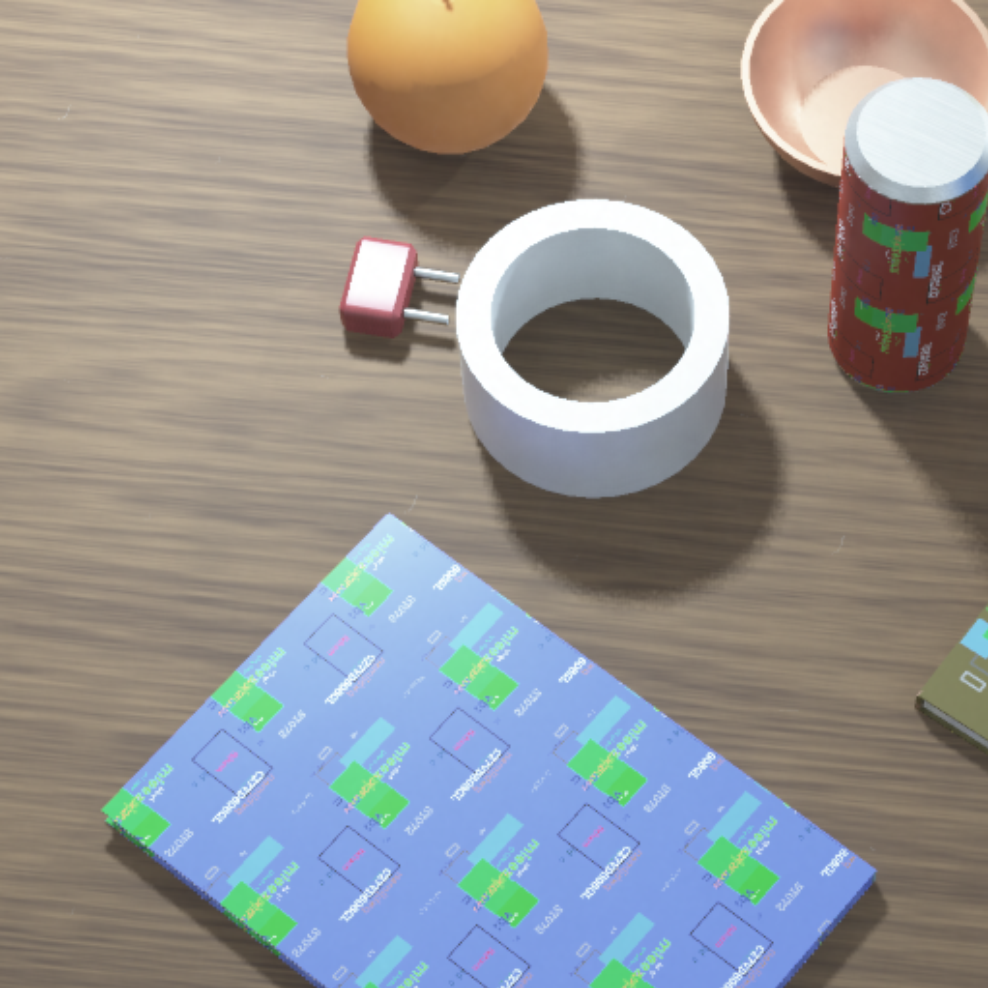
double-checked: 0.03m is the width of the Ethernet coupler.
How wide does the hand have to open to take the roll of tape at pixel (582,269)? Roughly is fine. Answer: 0.1m
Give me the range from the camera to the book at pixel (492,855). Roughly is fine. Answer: 1.18m
